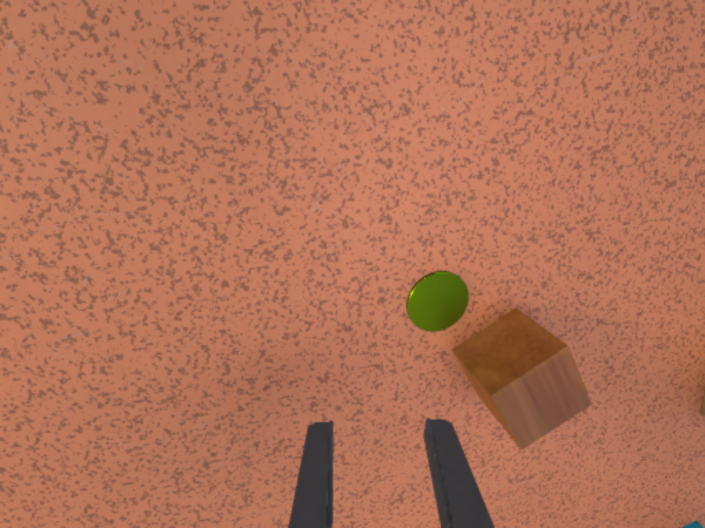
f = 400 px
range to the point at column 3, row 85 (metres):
0.106
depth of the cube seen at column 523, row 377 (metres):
0.14
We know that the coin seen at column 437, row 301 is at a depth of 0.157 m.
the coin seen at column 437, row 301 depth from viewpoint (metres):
0.157
